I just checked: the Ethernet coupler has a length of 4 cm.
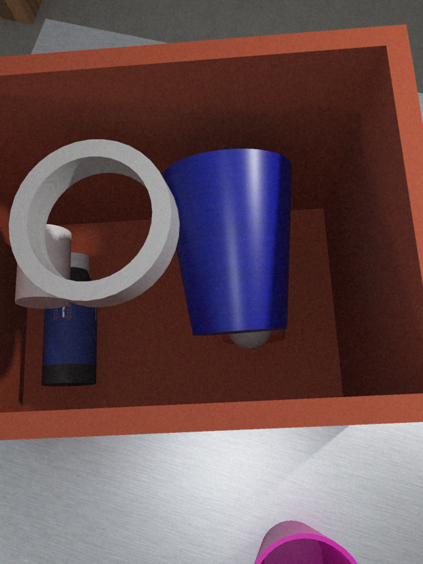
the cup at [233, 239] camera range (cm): 30
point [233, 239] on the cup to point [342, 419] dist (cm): 12
